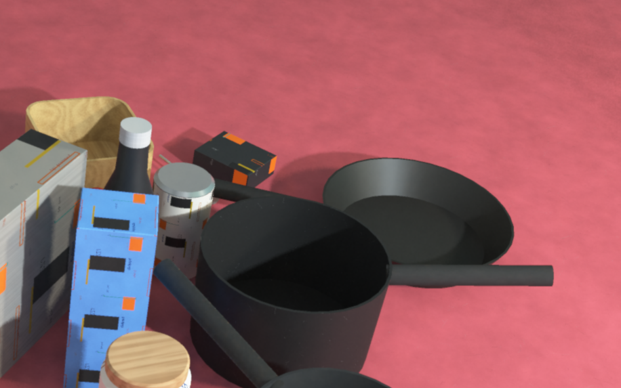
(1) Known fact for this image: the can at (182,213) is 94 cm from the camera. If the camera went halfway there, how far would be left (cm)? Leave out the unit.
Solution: 47
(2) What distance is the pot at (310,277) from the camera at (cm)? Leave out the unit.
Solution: 99.7
